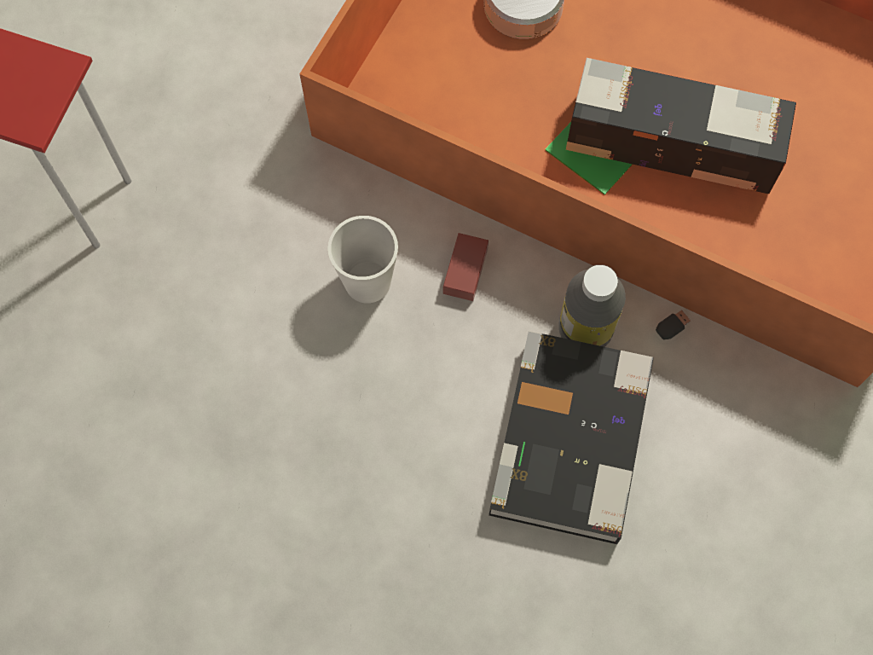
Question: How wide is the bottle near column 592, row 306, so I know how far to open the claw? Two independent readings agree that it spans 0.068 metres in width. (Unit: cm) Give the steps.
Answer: Actual span = 6.8 cm (from the question)
So the width is 6.8 cm.
